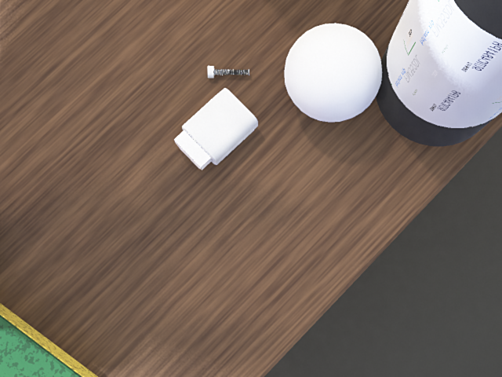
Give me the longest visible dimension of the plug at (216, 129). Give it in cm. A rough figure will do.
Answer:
4 cm
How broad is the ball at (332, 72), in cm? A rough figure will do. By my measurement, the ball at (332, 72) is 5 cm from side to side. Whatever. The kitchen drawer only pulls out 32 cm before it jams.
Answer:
5 cm
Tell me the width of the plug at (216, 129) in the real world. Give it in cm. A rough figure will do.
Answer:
3 cm
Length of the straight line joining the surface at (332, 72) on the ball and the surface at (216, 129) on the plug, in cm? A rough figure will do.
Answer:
7 cm
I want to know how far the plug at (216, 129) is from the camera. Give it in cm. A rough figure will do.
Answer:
35 cm
